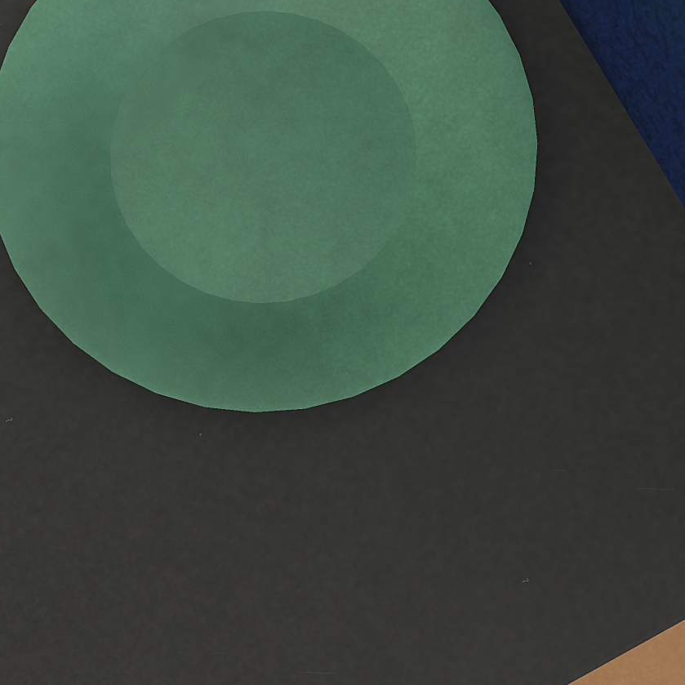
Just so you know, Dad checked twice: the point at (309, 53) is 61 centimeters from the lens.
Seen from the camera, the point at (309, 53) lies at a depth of 61 centimeters.
